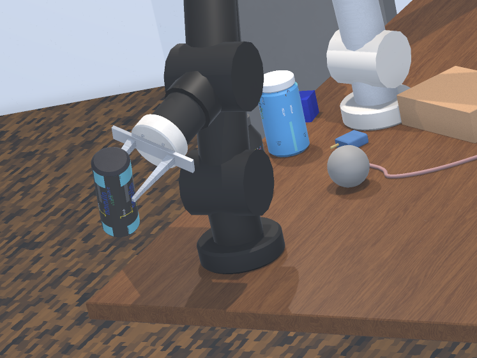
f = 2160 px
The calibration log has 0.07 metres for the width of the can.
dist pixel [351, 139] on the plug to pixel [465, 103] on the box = 0.27 metres
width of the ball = 0.09 metres
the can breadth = 0.07 metres
